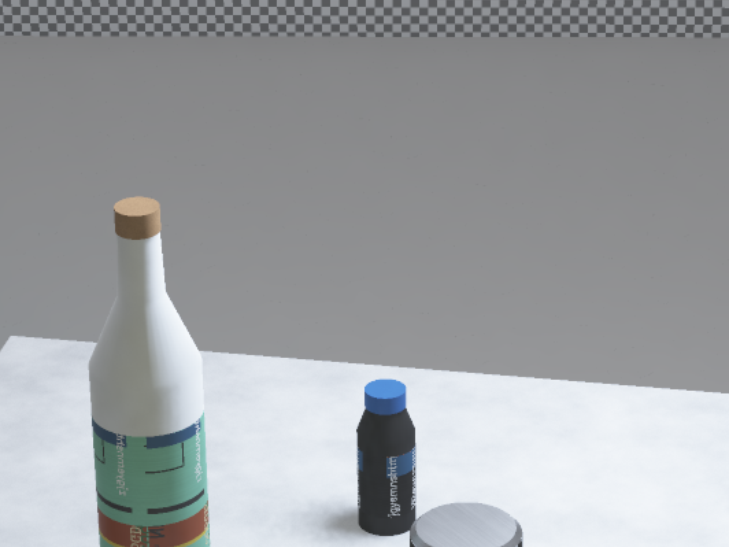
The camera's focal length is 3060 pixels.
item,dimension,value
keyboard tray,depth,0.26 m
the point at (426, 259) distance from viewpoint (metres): 4.15
